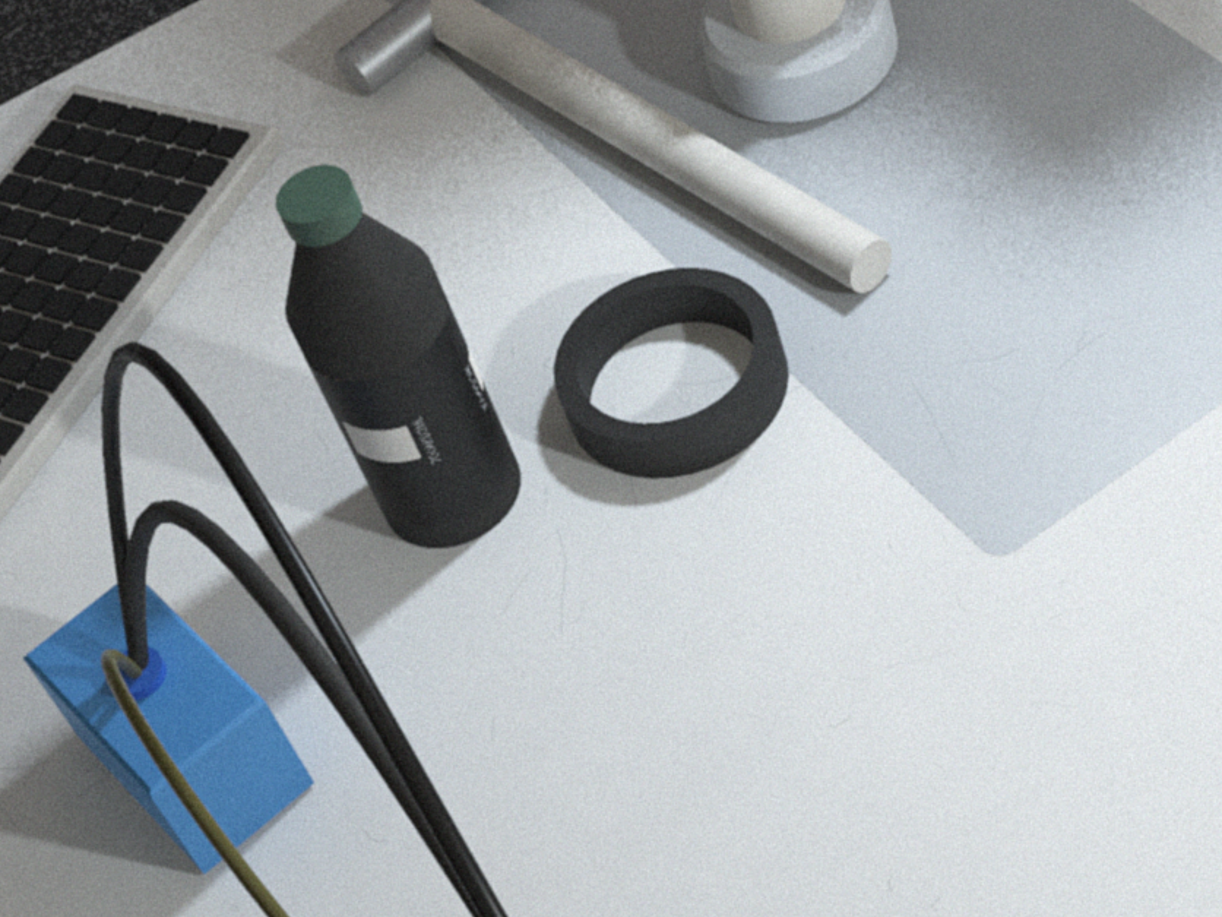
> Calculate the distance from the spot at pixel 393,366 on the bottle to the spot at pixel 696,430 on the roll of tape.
13.3 cm
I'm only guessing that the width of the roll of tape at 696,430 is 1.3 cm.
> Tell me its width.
9.4 cm
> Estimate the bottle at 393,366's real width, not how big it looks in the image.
5.9 cm
